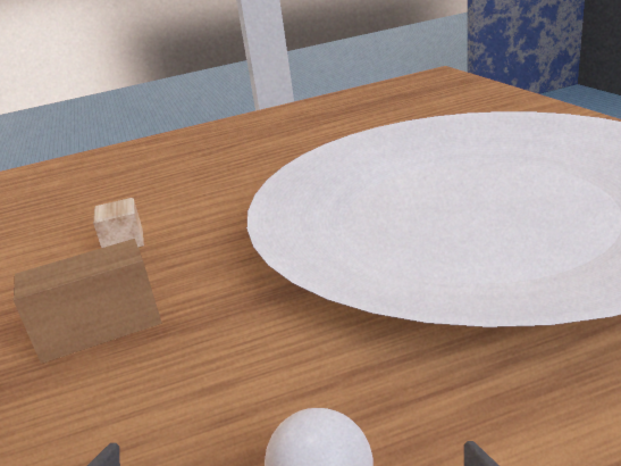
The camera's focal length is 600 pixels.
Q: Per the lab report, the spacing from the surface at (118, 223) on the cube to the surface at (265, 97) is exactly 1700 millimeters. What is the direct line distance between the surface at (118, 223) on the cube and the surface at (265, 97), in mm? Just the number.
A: 1700
